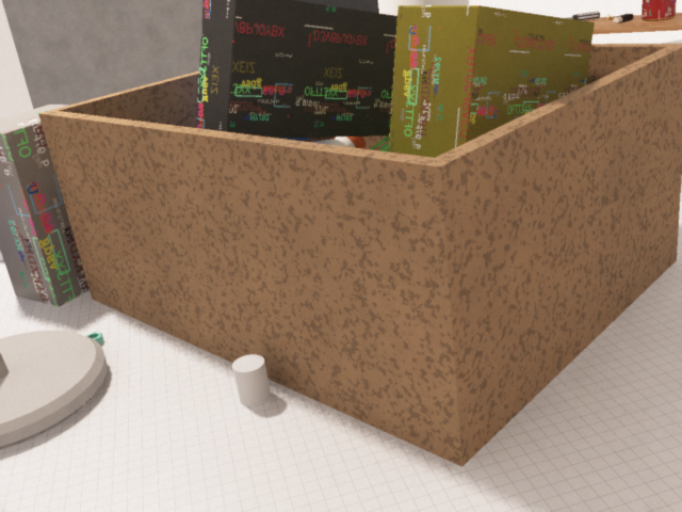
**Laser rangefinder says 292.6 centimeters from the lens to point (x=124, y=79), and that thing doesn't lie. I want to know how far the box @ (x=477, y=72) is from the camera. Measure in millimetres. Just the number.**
472

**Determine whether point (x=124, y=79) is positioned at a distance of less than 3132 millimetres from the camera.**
yes

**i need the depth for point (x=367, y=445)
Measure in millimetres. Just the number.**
466

